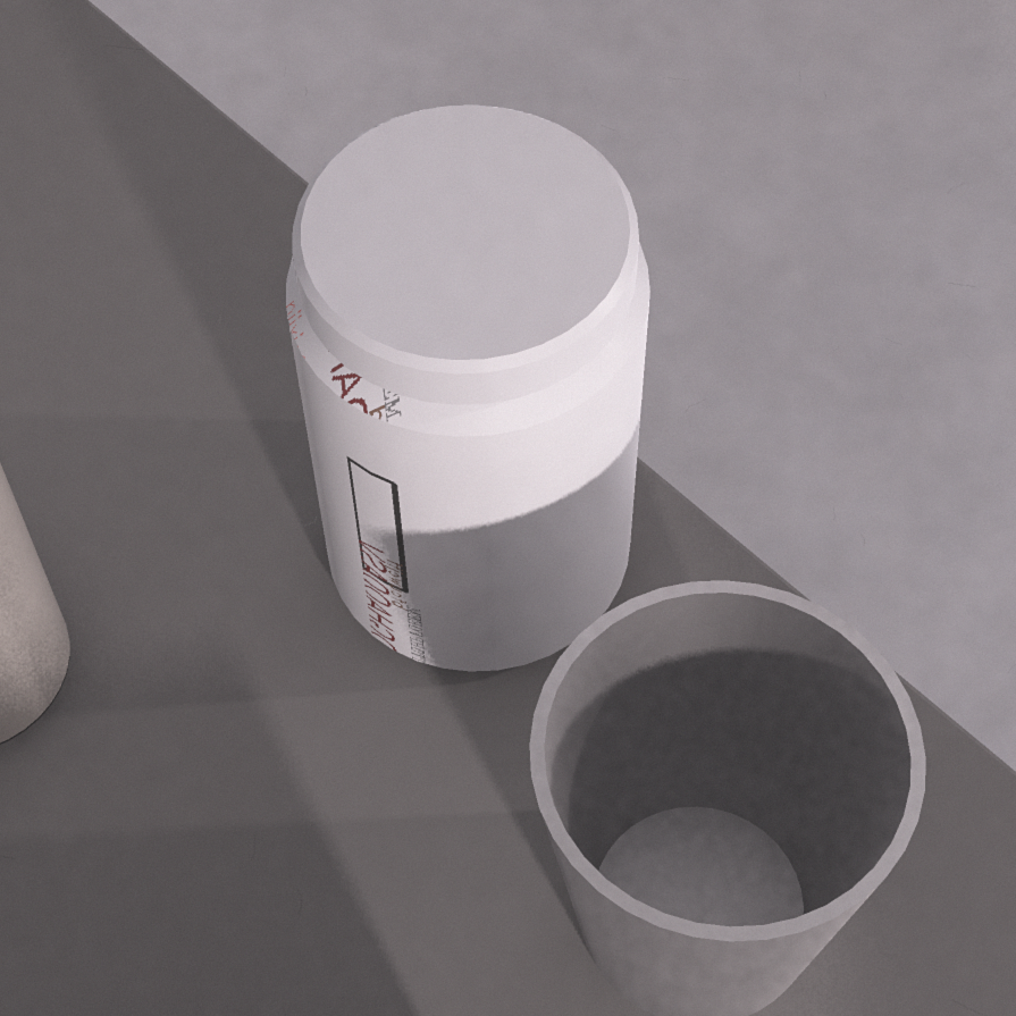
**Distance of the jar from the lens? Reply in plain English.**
I'd say 16.2 inches.

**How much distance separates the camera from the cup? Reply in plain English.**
Approximately 19.2 inches.

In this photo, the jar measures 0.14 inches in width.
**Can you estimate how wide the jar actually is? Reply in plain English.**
About 3 inches, going by the photo. Is 0.14 inches a typo?

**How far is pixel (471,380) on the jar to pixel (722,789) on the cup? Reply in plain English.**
They're about 5.3 inches apart.

